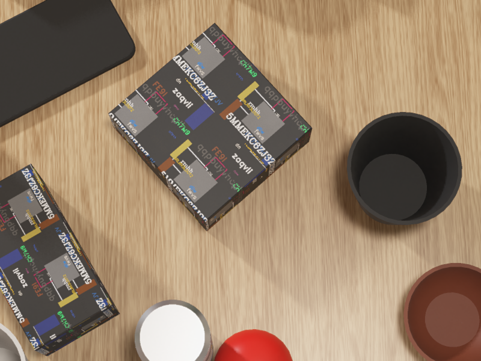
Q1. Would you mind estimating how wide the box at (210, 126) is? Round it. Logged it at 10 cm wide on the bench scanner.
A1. Width-wise, the box at (210, 126) comes in at 10 cm.

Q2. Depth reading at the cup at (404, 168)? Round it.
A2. The cup at (404, 168) has a depth from the camera of 94 cm.

